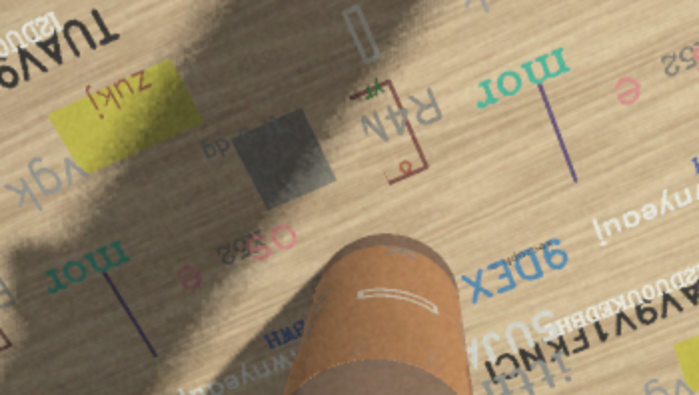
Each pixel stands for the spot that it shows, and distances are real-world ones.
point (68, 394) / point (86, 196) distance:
3.3 inches
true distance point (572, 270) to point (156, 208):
6.3 inches
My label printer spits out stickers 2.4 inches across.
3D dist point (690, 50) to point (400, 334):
6 inches
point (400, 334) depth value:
9 inches
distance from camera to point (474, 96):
11.8 inches
